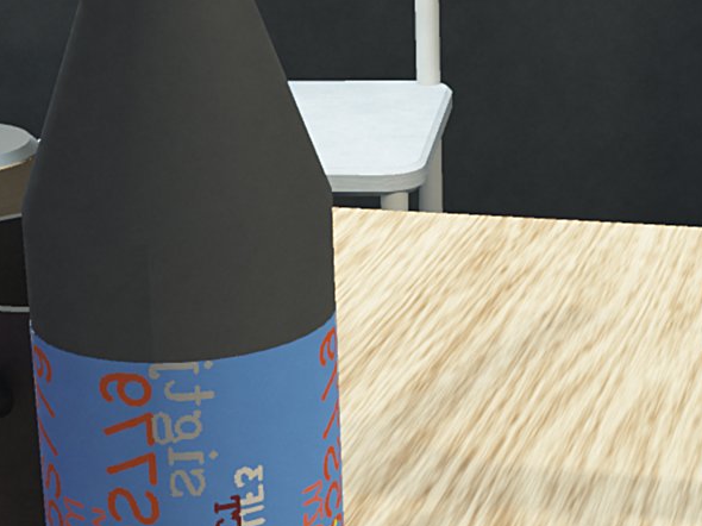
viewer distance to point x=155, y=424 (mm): 363
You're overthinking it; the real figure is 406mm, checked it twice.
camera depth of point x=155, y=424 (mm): 406
